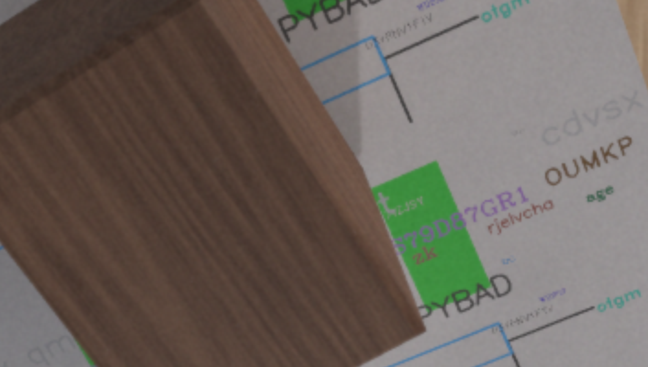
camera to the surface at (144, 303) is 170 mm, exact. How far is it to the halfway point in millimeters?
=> 85 mm
